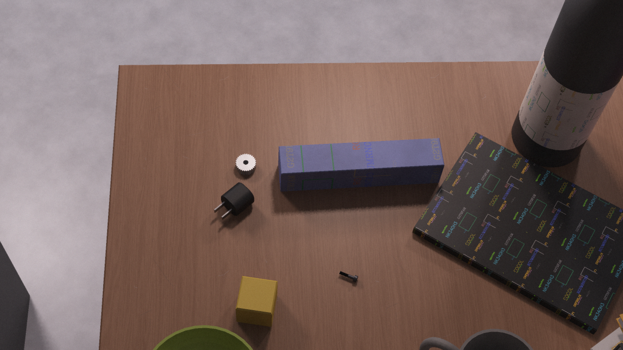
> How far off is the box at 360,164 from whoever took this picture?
1.085 meters
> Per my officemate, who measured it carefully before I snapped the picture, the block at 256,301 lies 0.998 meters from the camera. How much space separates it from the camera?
0.998 meters
